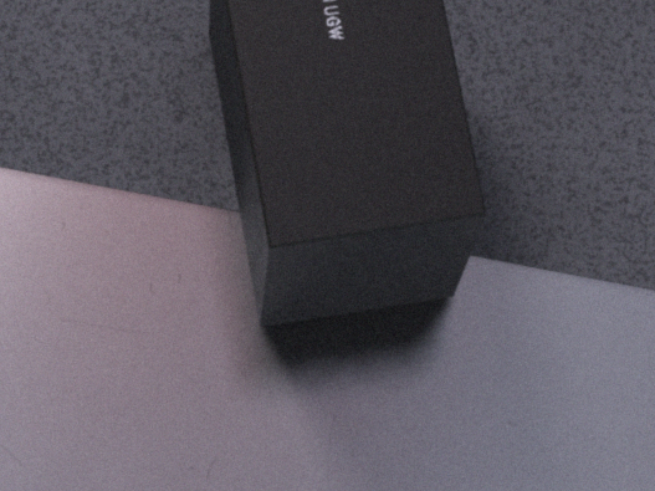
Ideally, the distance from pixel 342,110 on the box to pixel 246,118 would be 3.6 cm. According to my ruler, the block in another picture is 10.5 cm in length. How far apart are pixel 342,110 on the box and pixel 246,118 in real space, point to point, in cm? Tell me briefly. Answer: roughly 2.7 cm
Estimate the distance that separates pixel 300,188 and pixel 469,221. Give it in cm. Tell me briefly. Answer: approx 4.8 cm
